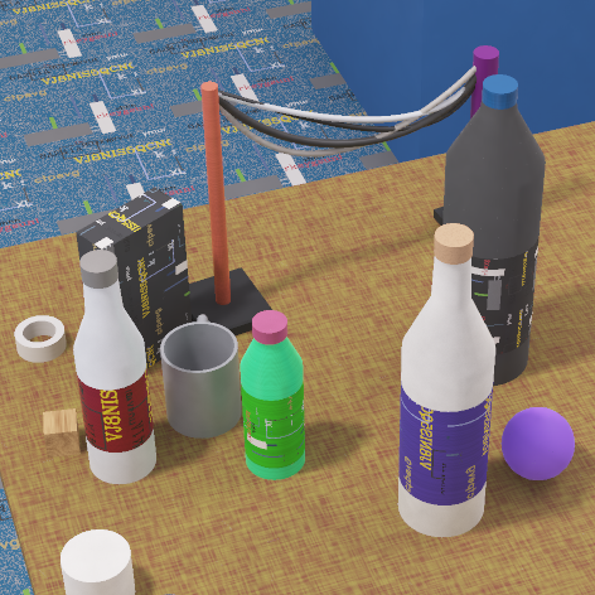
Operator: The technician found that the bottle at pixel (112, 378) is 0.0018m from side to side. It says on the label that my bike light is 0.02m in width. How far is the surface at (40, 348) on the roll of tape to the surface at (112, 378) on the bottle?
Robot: 0.22m.
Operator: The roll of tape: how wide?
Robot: 0.05m.
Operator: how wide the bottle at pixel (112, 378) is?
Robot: It looks closer to 0.06m, so I'd double-check that 0.0018m.
